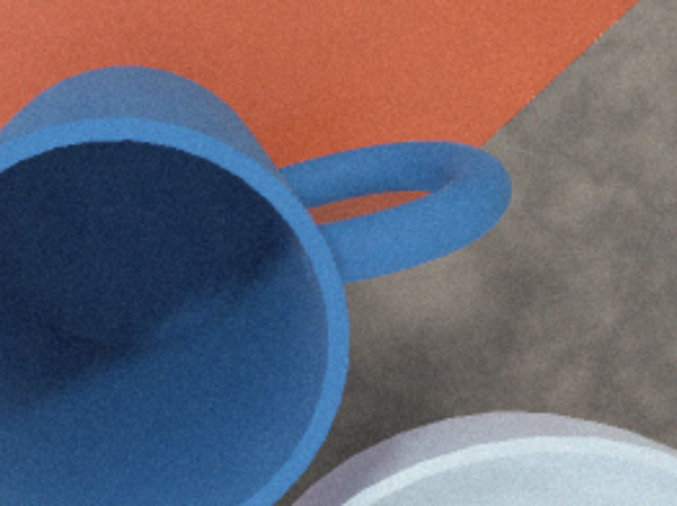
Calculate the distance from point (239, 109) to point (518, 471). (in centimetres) 10.8 centimeters
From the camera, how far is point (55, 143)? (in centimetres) 13 centimeters
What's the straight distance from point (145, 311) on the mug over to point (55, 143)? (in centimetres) 9.8 centimeters
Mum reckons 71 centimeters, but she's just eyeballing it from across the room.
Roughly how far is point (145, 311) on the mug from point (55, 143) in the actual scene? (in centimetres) 9.8 centimeters
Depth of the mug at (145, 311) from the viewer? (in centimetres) 22.3 centimeters
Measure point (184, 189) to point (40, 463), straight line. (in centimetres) 7.5 centimeters
